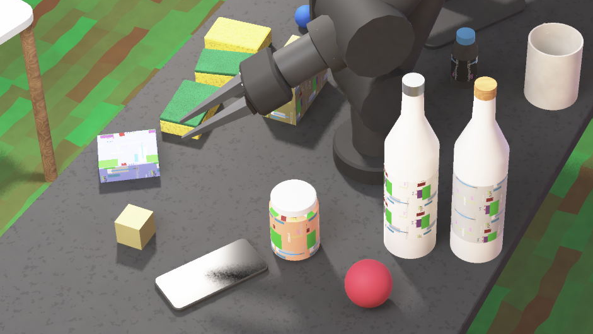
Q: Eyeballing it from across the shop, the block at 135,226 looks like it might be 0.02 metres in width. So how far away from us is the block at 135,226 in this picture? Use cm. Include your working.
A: True size ≈ 5.9 cm
Opposite edges: (116, 220), (153, 233)
Apparent size = √((153 - 116)² + (233 - 220)²) = 39 px
Focal length ≈ 1560 px
Distance from the camera = focal length × true size / apparent size = 1560 × 5.9 / 39 = 236.0 cm
